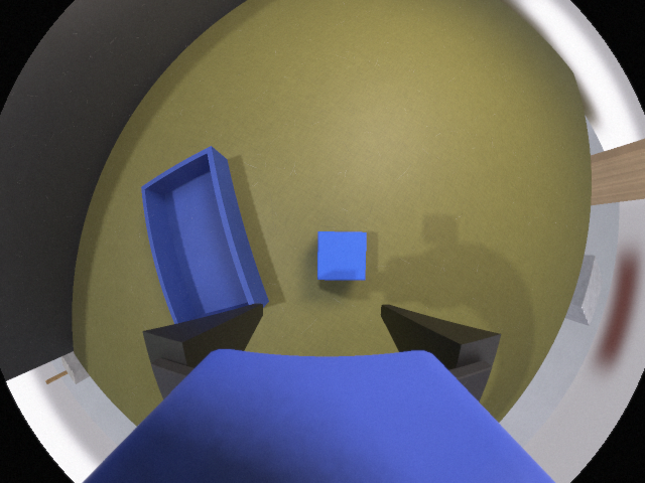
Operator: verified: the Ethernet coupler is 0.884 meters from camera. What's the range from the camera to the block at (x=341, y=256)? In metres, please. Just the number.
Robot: 0.194
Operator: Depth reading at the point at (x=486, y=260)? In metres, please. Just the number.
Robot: 0.238
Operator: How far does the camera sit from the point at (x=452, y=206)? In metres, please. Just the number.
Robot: 0.238
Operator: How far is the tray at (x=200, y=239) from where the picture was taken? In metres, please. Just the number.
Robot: 0.236
